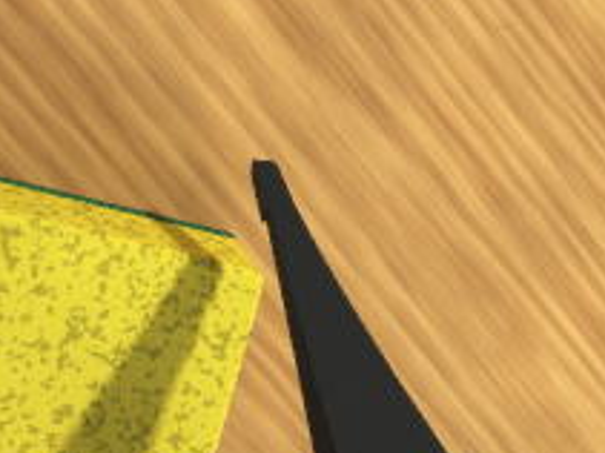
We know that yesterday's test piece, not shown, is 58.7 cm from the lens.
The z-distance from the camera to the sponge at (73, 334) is 15.4 cm.
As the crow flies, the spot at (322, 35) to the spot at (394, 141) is 4.4 cm.
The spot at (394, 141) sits 21 cm from the camera.
